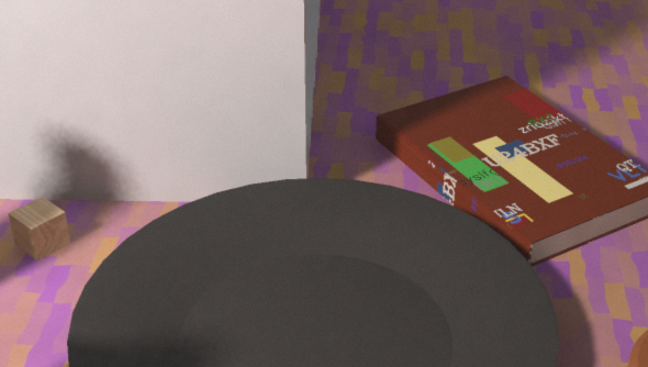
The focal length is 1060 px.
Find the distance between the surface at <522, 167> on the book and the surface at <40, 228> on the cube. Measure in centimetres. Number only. 31
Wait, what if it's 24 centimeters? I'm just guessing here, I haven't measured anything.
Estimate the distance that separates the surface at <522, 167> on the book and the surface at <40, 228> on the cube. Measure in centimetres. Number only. 31
